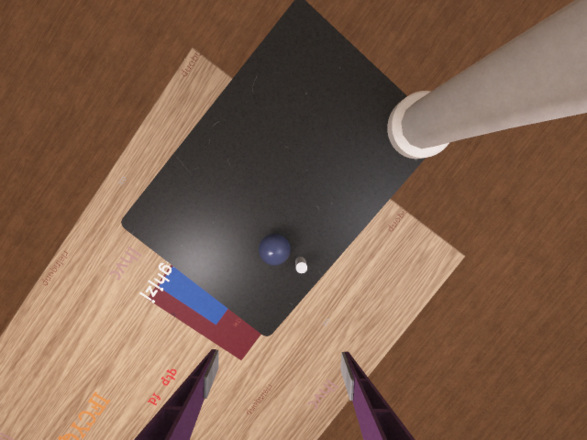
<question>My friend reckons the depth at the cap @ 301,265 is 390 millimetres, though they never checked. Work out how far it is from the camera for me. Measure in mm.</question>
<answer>approximately 388 millimetres</answer>
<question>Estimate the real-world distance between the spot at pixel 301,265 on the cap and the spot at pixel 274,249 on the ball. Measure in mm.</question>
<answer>approximately 46 millimetres</answer>
